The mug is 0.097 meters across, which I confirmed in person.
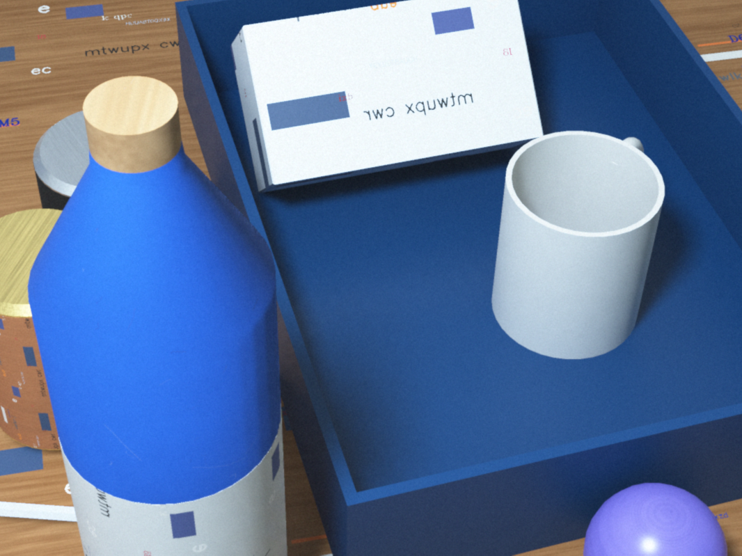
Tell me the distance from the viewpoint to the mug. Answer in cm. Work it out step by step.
True size = 9.7 cm, as given
Edges: (499, 236), (651, 253)
Size in pixels = √((651 − 499)² + (253 − 236)²) = 153 px
Focal length ≈ 1430 px
Distance from the camera = focal length × true size / size in pixels = 1430 × 9.7 / 153 = 90.7 cm
